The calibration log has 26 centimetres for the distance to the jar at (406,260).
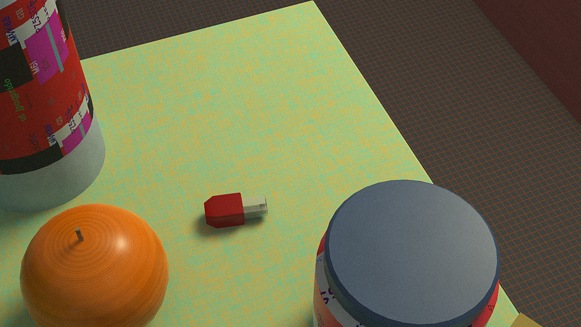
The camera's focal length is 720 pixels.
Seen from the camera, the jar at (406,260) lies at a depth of 26 centimetres.
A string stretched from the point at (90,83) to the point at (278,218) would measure 14 centimetres.
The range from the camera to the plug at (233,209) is 35 centimetres.
